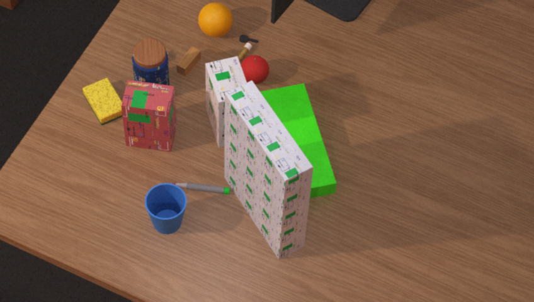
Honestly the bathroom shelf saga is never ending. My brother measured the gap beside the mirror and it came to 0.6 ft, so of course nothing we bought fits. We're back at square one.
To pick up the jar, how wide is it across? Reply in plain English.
I'd say 0.2 ft.

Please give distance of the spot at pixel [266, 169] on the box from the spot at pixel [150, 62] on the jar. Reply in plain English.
Around 1.3 ft, point to point.

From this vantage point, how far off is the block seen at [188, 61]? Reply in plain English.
That's 8.7 ft.

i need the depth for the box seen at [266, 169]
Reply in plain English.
It's about 7.4 ft away.

